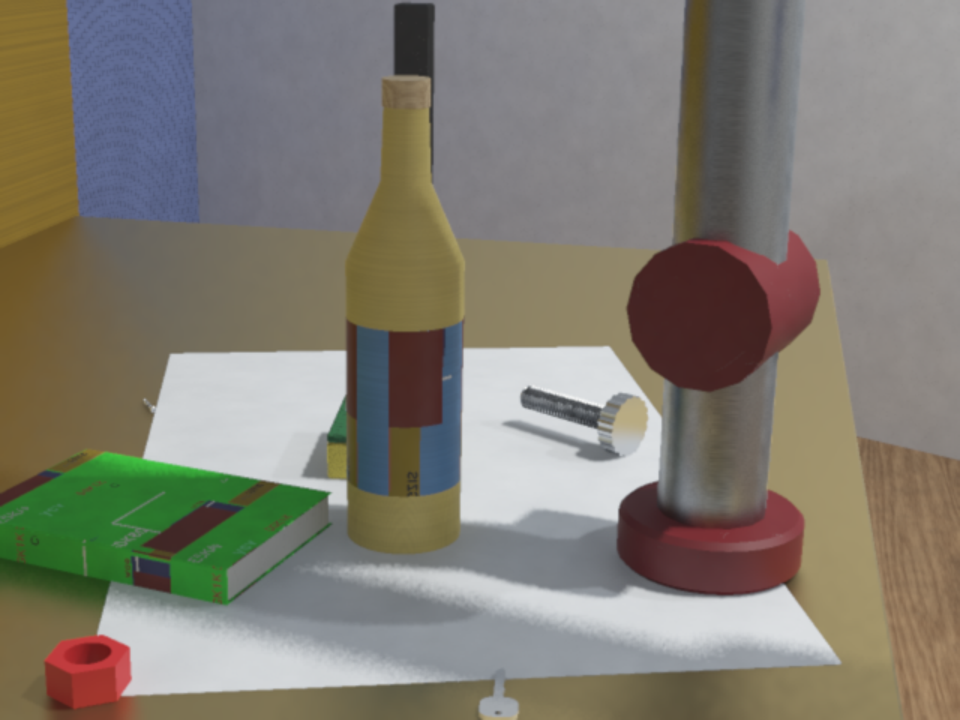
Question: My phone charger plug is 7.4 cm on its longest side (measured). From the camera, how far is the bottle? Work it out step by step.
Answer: Actual size ≈ 30.4 cm
Opposite edges: (405, 75), (405, 554)
Size in pixels = 554 - 75 = 479 px
Focal length ≈ 1490 px
Distance from the camera = focal length · actual size / size in pixels = 1490 · 30.4 / 479 = 94.6 cm
